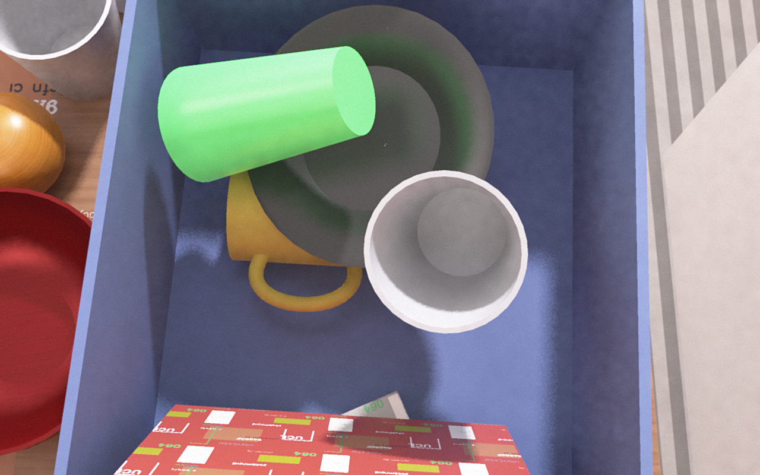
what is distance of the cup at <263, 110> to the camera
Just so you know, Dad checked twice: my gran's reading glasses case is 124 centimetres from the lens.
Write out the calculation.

Real size ~ 12.8 cm
Endpoints: (160, 128), (374, 101)
Size in pixels = sqrt((374 - 160)**2 + (128 - 101)**2) = 216 px
Focal length ~ 910 px
Depth = focal length * real size / size in pixels = 910 * 12.8 / 216 = 53.9 cm
